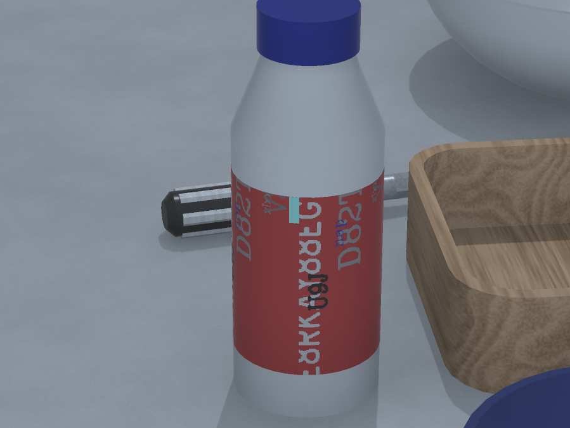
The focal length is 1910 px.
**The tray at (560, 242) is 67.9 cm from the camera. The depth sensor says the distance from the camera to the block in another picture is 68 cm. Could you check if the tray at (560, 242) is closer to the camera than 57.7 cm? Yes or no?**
no

